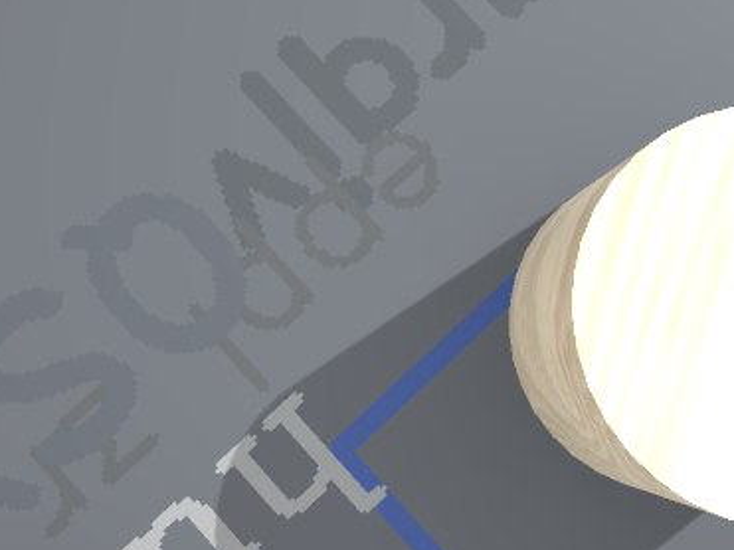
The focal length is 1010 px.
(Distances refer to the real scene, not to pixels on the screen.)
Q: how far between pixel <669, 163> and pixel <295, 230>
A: 2.5 in
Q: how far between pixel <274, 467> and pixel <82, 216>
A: 2 in
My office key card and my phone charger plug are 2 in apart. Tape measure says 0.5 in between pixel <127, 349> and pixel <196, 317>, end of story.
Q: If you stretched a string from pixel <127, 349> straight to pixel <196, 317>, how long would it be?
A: 0.5 in
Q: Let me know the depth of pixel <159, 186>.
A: 6.8 in
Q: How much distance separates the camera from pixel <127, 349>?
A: 6.7 in
